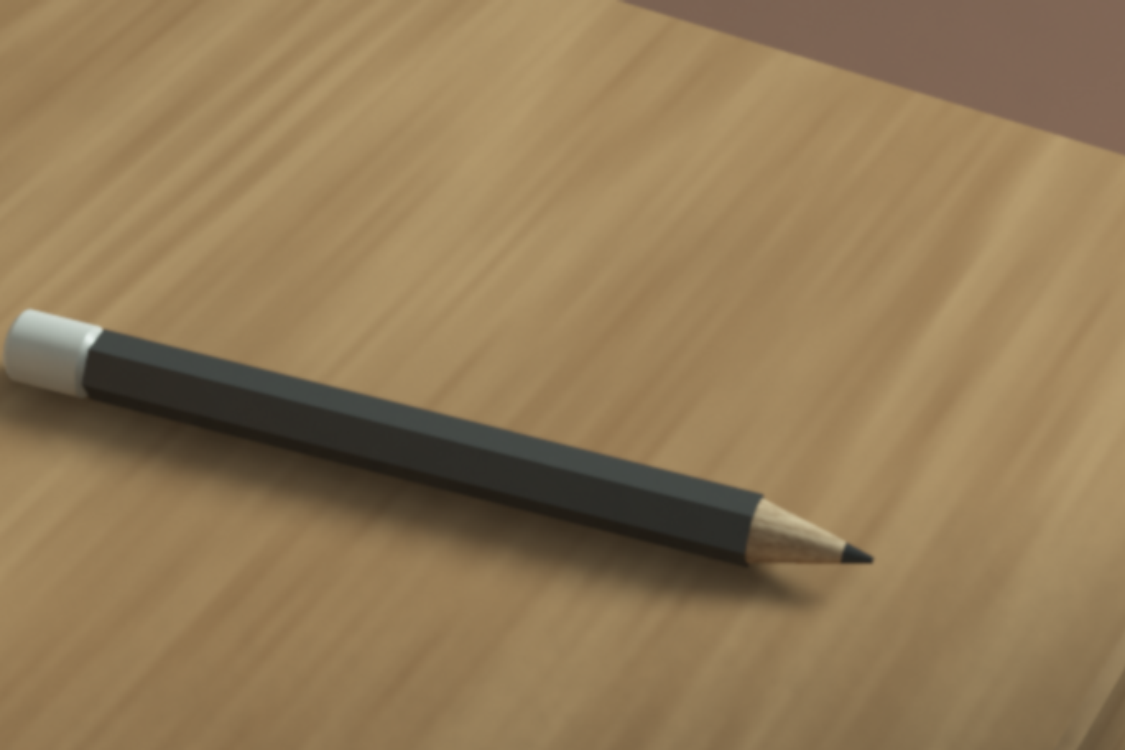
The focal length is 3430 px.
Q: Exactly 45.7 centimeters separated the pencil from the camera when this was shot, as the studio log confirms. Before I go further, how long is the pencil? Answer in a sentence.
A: The true length of the pencil, not its pixel size, is 12.2 centimeters.
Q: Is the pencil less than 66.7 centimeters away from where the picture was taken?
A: yes
